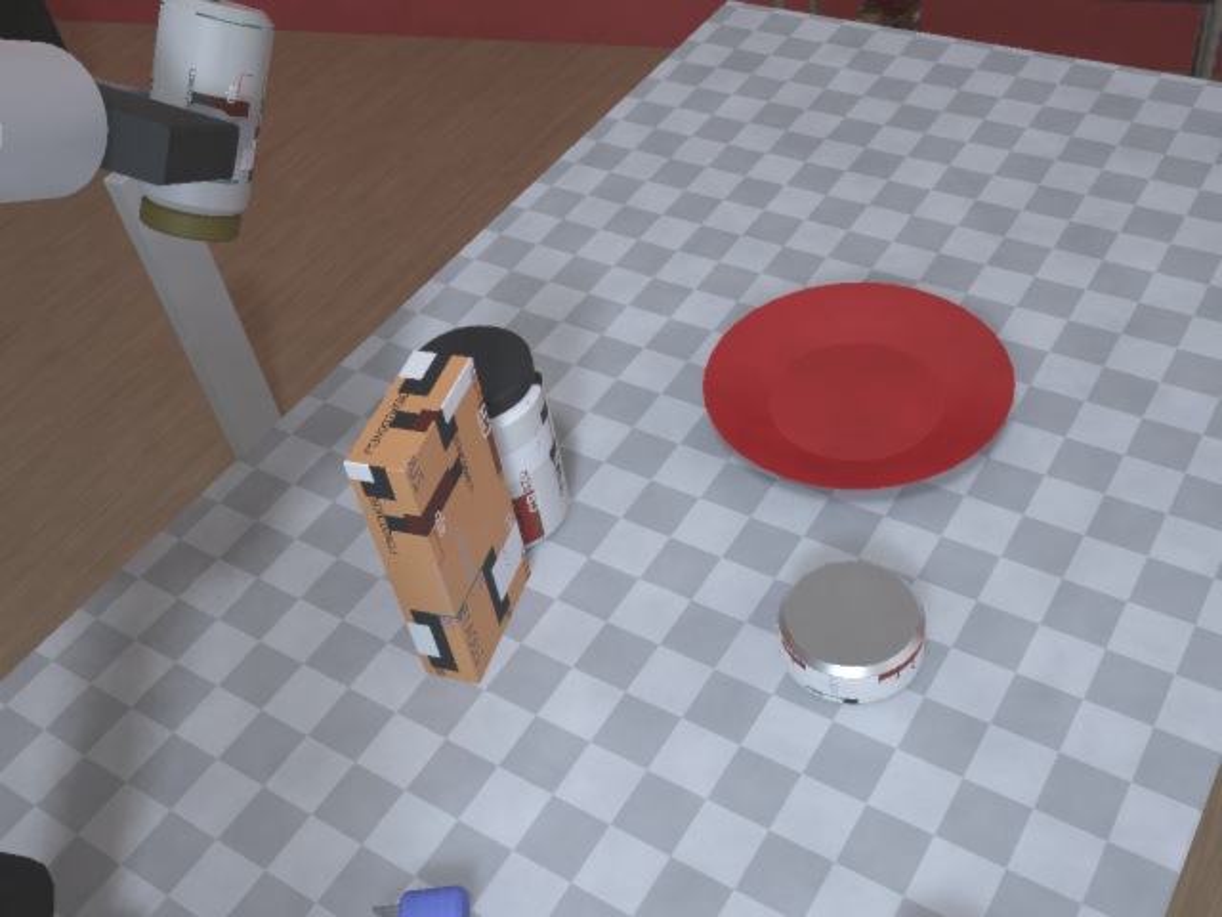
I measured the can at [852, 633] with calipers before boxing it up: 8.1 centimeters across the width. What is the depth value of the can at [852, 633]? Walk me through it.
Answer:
Physical size = 8.1 cm (given)
Opposite edges: (779, 633), (923, 633)
Size in pixels = 923 - 779 = 144 px
Focal length ≈ 1300 px
Depth = focal length · physical size / size in pixels = 1300 · 8.1 / 144 = 73.1 cm
